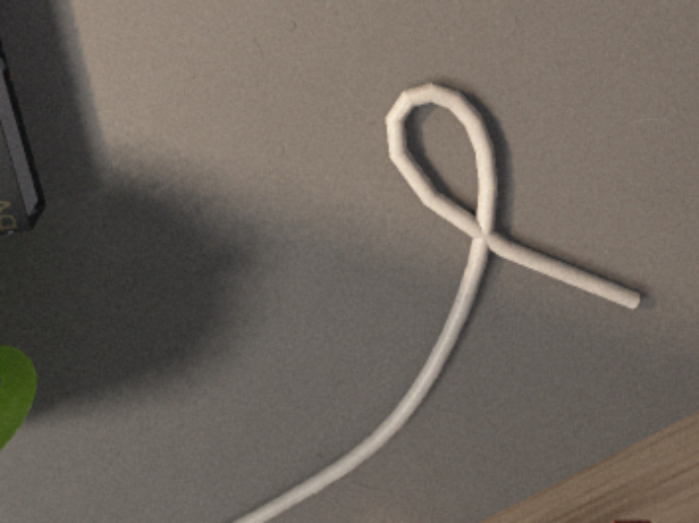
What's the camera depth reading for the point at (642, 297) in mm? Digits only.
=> 328
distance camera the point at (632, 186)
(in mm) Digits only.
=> 310
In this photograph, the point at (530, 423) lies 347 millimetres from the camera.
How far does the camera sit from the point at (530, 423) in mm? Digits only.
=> 347
